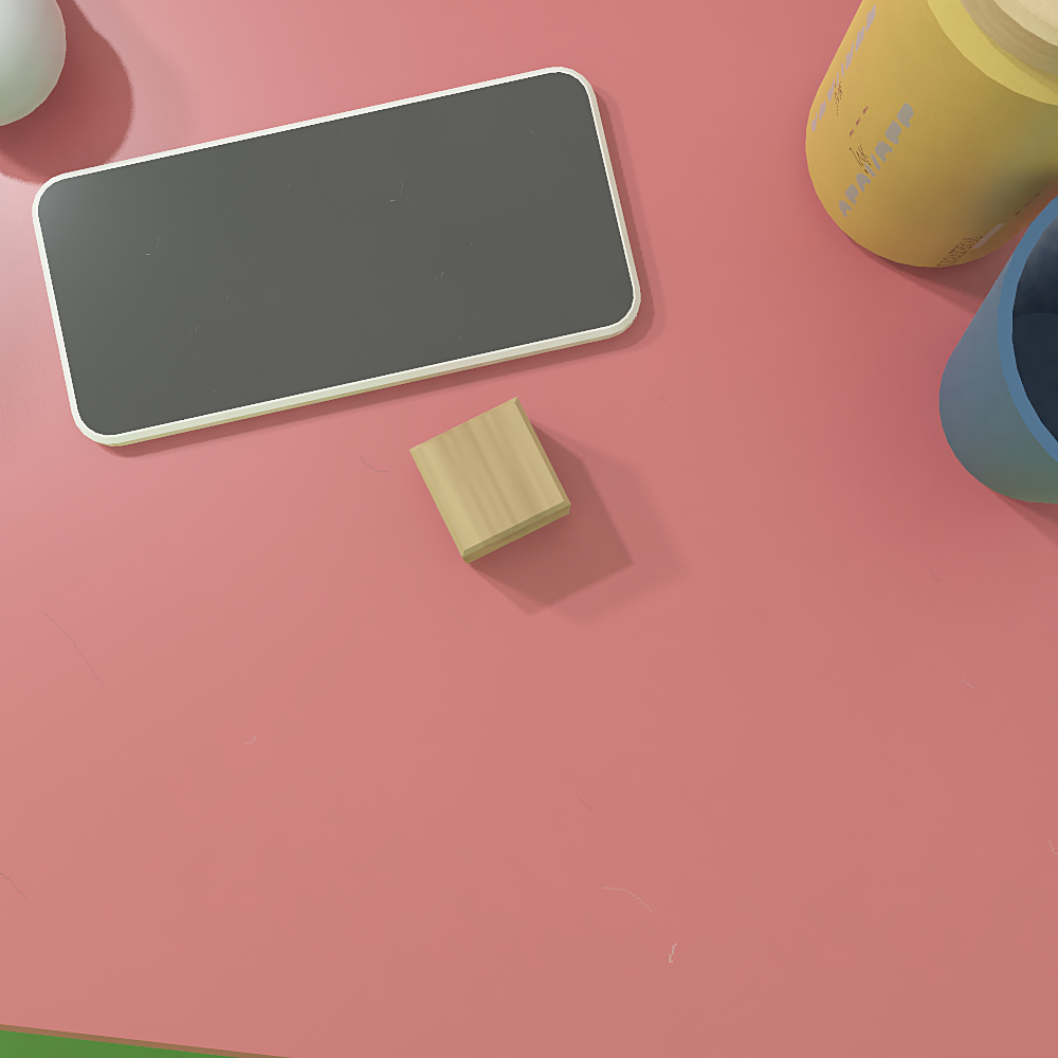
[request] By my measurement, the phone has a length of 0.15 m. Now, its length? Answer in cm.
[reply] 15
